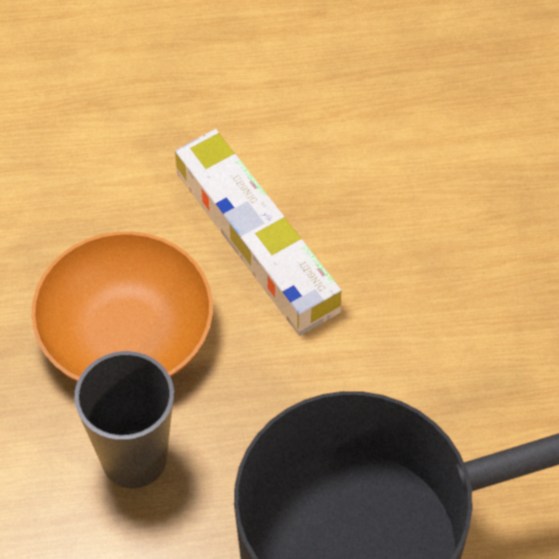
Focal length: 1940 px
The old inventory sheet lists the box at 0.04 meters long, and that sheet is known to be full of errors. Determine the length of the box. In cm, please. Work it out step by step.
Distance from the camera ≈ 157.9 cm
Opposite edges: (191, 143), (325, 320)
Size in pixels = √((325 − 191)² + (320 − 143)²) = 222 px
Actual size = distance from the camera × size in pixels ÷ focal length = 157.9 × 222 ÷ 1940 = 18.1 cm
